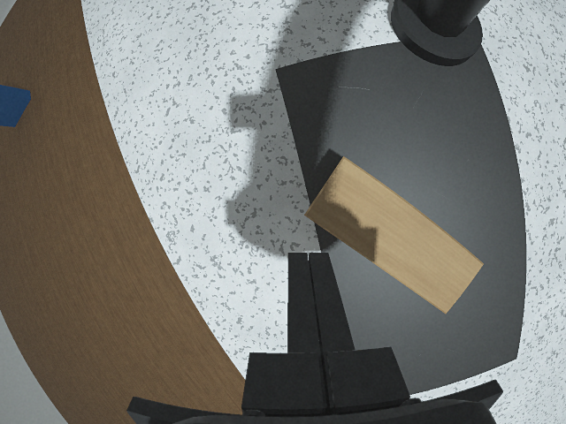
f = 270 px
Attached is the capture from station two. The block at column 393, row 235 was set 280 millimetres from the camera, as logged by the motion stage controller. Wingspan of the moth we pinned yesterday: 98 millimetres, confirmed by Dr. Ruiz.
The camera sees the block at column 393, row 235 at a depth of 280 millimetres.
